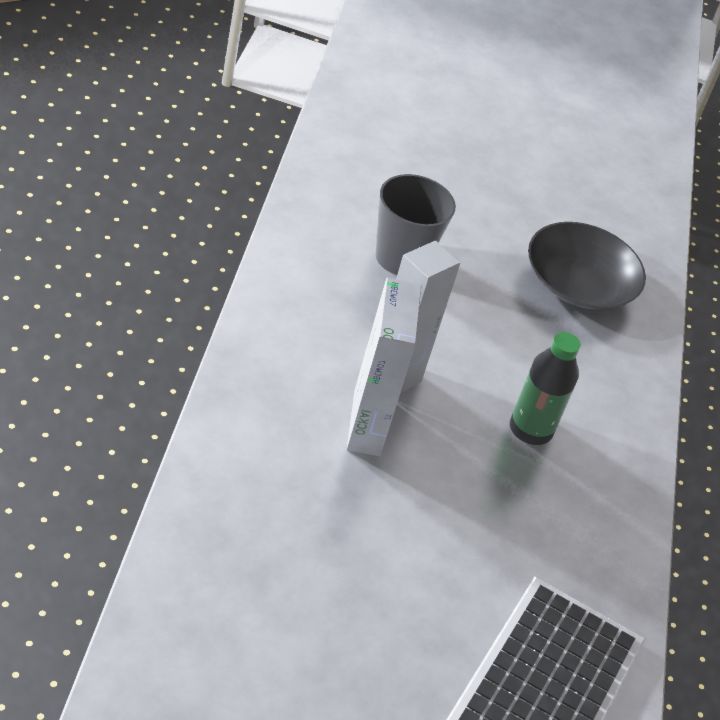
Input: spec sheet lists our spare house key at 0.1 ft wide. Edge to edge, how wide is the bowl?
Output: It measures about 0.5 ft.
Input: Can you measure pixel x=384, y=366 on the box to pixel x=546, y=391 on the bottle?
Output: 0.7 ft
